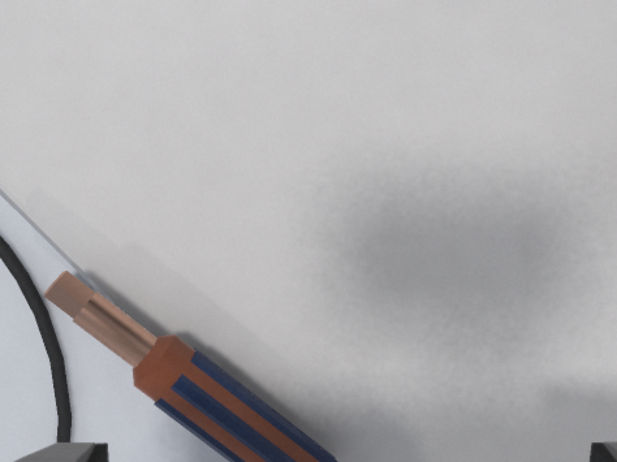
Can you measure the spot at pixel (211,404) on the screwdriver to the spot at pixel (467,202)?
9 centimeters
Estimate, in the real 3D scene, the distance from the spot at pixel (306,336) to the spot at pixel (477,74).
9 centimeters
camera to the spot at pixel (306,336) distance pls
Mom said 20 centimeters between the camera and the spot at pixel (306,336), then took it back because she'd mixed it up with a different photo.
19 centimeters
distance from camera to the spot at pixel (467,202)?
18 centimeters
